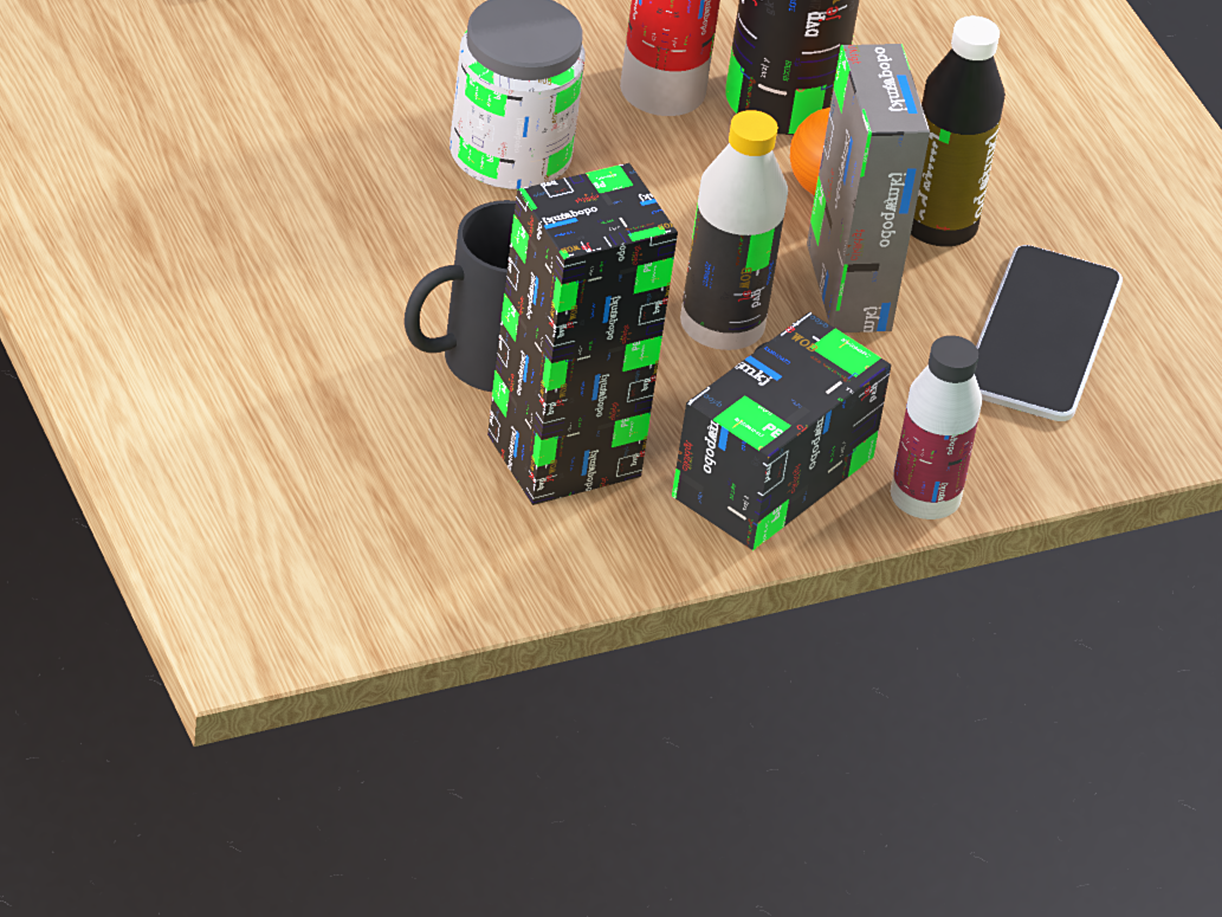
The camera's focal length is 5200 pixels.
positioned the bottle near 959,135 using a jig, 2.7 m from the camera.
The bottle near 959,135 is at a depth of 2.7 m.
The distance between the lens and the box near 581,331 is 2.5 m.
